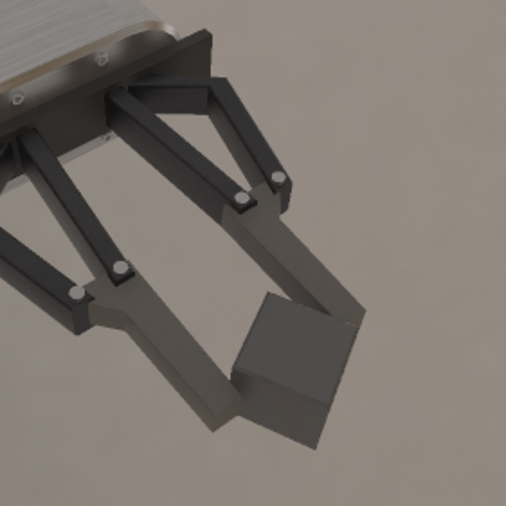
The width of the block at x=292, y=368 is 2.6 cm.
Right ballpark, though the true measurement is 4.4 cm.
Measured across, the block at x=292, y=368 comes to 4.4 cm.
